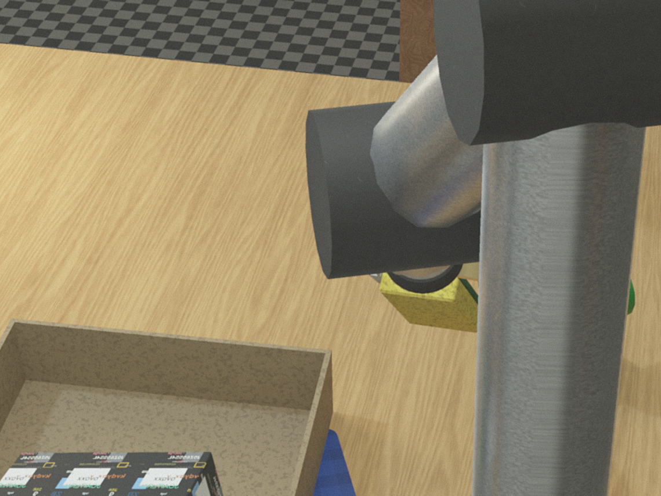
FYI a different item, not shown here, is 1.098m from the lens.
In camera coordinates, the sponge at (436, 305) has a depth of 1.158m.
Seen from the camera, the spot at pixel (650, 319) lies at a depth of 1.428m.
